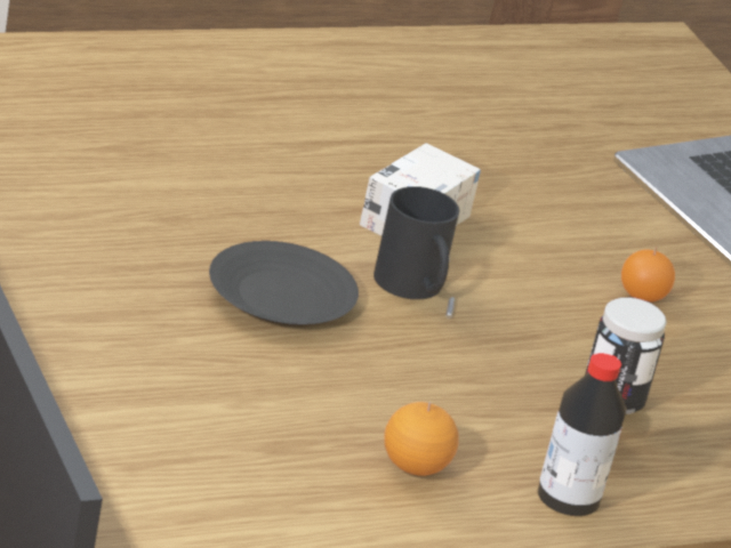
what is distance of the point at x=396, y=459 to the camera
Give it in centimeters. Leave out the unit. 280
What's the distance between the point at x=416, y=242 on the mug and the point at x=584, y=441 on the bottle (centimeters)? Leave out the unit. 40
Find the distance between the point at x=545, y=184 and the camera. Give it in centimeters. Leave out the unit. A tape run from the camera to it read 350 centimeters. 350
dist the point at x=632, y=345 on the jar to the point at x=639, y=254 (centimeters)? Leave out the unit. 27
